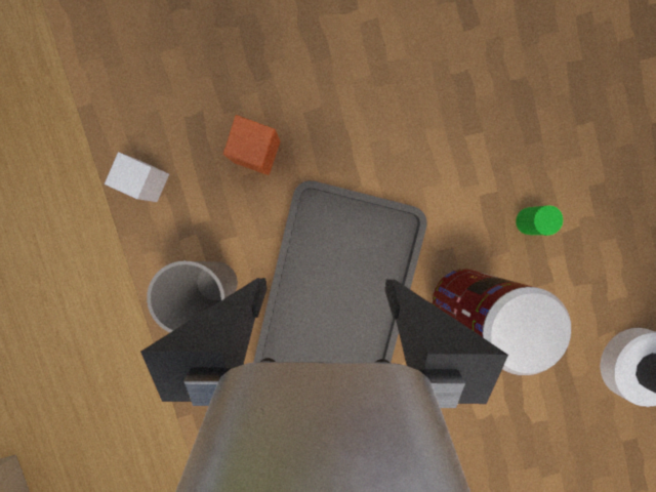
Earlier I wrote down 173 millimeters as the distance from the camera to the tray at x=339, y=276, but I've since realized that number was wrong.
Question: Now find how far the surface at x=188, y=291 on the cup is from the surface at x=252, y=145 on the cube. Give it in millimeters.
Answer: About 169 millimeters

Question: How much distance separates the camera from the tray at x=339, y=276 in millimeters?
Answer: About 324 millimeters

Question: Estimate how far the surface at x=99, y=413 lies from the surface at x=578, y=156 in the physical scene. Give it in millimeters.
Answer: About 1699 millimeters

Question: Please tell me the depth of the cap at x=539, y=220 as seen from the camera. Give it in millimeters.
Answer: About 302 millimeters

